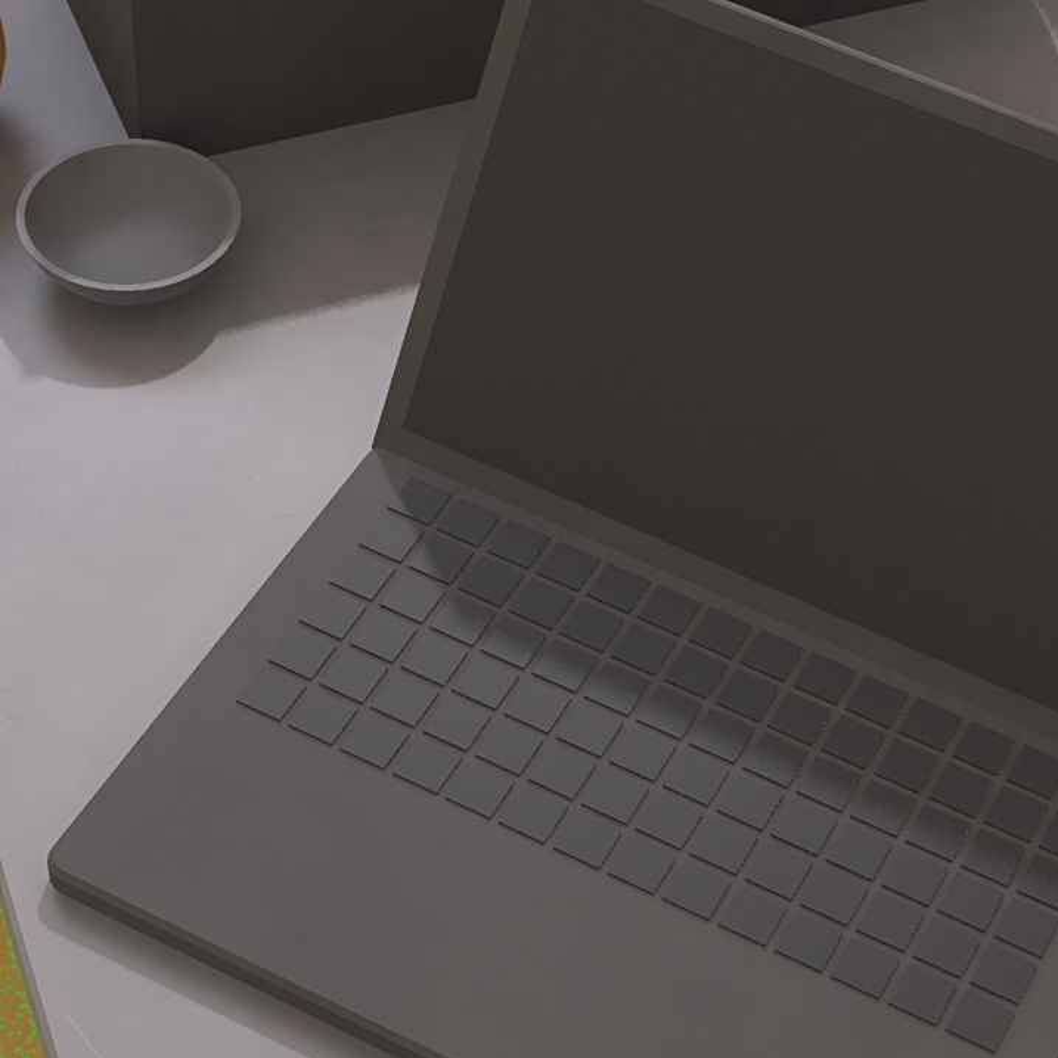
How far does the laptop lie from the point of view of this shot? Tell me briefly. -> Roughly 0.963 m from the viewpoint.
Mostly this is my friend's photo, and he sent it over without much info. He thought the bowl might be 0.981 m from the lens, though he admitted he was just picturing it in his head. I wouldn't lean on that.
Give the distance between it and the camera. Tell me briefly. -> It's 1.071 m away.
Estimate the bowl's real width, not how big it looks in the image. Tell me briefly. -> Maybe 0.079 m.
